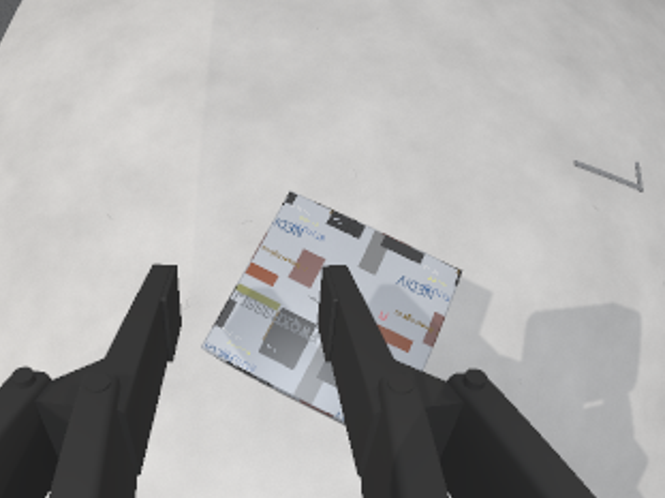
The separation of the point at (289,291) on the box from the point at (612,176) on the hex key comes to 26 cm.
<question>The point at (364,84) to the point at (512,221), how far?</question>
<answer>13.3 cm.</answer>
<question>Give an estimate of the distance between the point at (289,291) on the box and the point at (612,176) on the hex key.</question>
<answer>26 cm.</answer>
